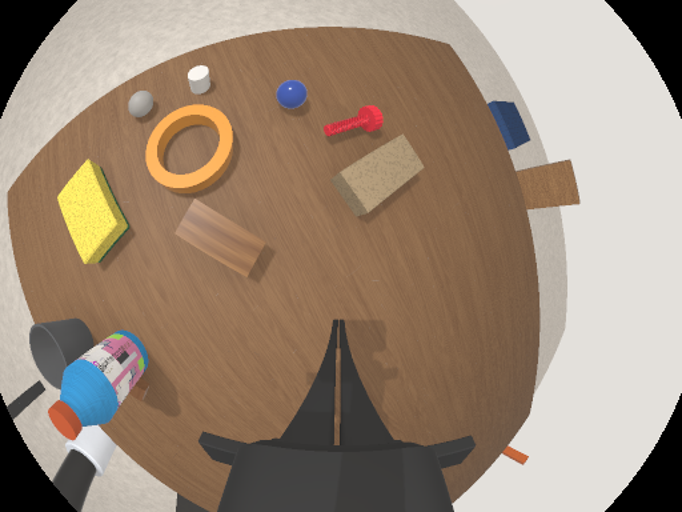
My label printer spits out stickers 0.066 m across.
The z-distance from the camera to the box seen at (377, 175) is 0.268 m.
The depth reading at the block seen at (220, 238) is 0.201 m.
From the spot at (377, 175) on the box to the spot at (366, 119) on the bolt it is 0.087 m.
